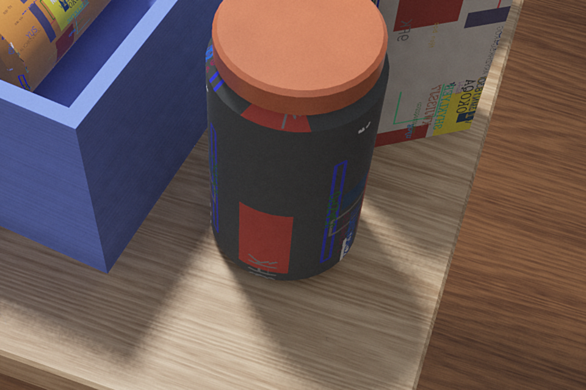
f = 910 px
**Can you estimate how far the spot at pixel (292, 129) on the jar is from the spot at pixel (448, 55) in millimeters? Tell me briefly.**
About 146 millimetres.

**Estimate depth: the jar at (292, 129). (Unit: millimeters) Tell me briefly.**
The jar at (292, 129) sits about 373 millimetres away.

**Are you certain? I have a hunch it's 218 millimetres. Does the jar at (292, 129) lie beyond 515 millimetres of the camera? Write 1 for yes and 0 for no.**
0

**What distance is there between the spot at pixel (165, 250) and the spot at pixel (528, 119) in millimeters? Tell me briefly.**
approx 1428 millimetres

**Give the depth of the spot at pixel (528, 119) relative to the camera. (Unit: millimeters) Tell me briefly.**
Somewhere near 1800 millimetres.

